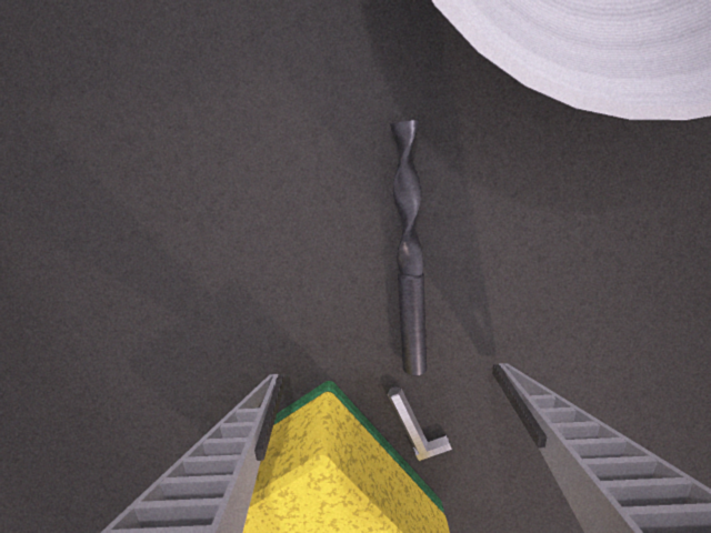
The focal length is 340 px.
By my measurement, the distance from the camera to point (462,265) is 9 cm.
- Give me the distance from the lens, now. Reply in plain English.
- Measured from the camera, point (462,265) is 9 cm away.
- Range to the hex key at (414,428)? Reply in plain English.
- Relative to the camera, the hex key at (414,428) sits at a depth of 10.1 cm.
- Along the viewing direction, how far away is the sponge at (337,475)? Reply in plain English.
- In camera coordinates, the sponge at (337,475) has a depth of 7.5 cm.
